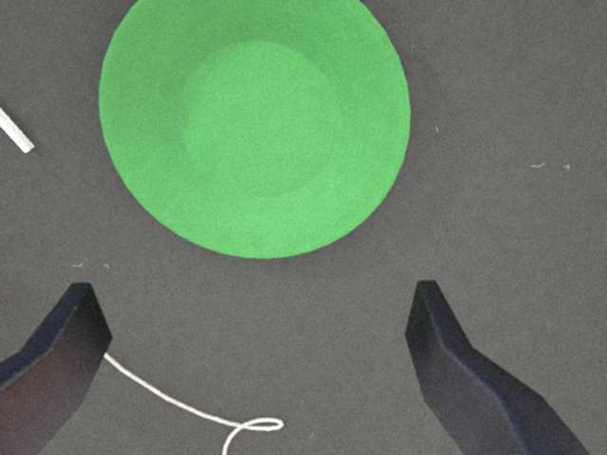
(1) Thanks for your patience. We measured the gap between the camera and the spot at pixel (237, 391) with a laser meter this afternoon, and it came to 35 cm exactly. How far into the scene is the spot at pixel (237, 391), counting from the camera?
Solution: 35 cm
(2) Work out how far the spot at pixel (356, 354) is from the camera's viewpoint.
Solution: 32.7 cm
